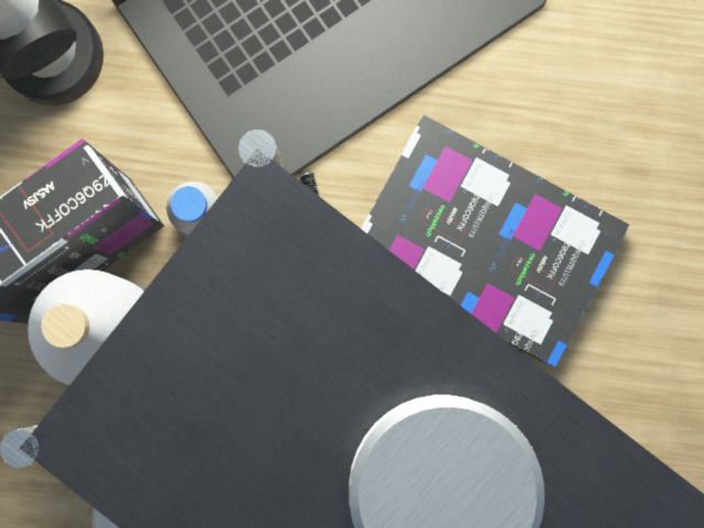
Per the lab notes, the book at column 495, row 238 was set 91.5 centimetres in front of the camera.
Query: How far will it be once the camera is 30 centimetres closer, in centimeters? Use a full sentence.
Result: Going by the figure you gave, it's 61.5 centimetres.
